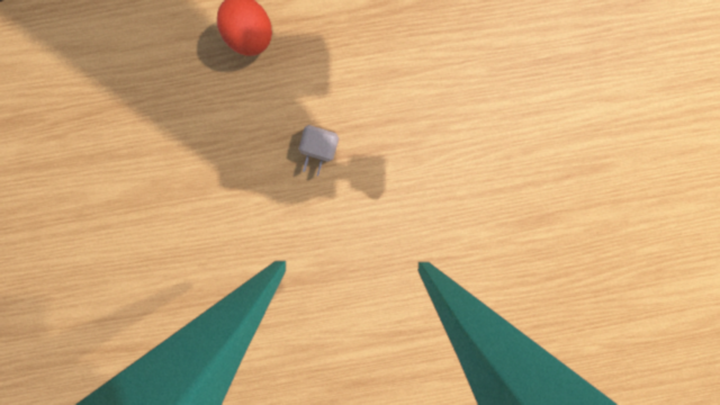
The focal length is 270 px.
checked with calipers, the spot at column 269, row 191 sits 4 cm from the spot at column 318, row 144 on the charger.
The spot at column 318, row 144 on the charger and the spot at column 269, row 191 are 4 cm apart.
